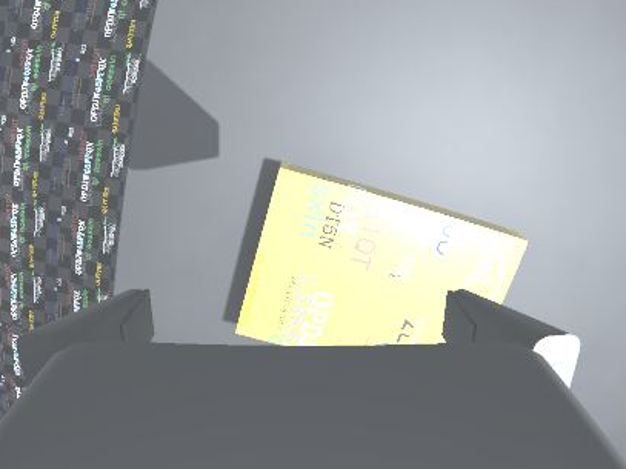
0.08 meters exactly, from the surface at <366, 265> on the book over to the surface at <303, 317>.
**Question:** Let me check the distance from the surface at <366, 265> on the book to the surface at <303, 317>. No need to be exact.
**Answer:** 0.08 meters.

